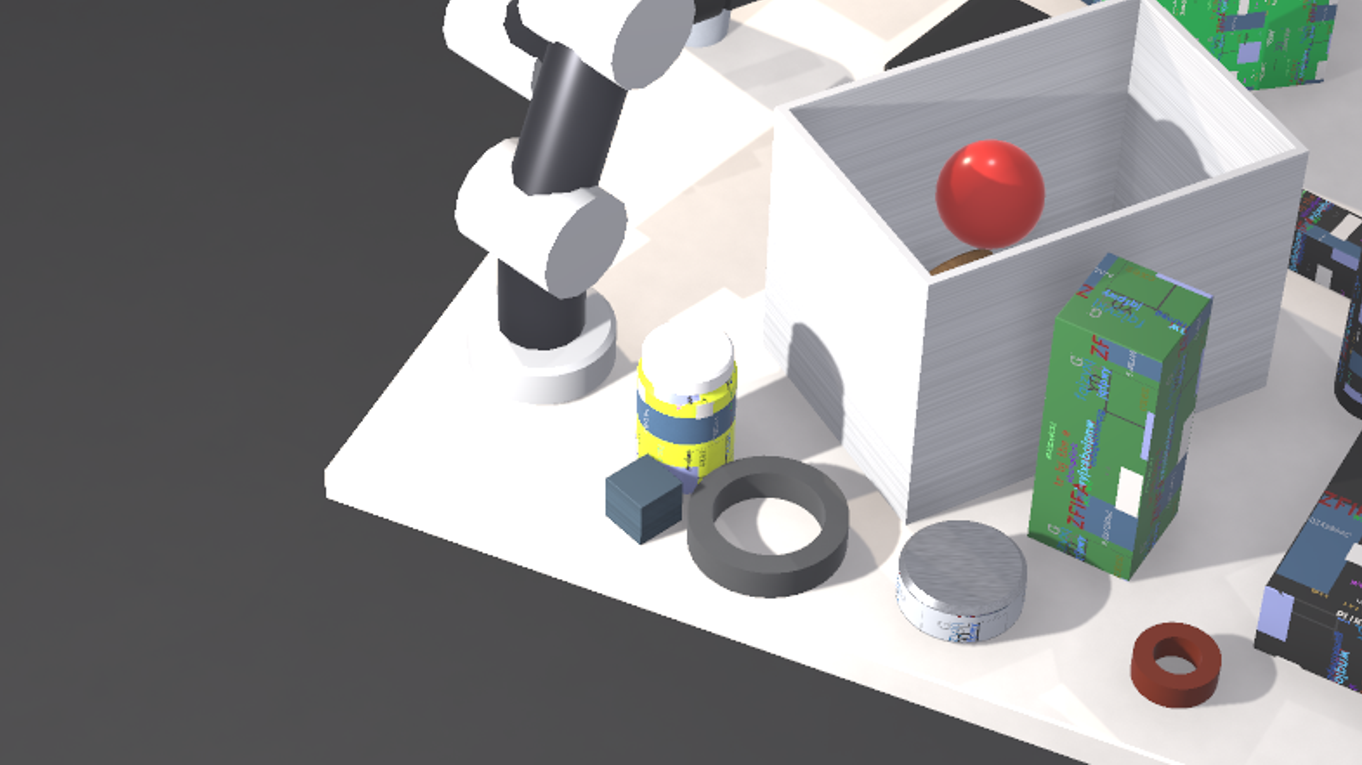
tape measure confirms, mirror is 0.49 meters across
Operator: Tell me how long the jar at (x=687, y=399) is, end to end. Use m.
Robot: 0.12 meters
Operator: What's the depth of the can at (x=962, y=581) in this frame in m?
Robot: 2.25 meters
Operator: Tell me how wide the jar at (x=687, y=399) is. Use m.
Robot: 0.06 meters
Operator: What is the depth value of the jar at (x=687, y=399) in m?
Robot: 2.28 meters
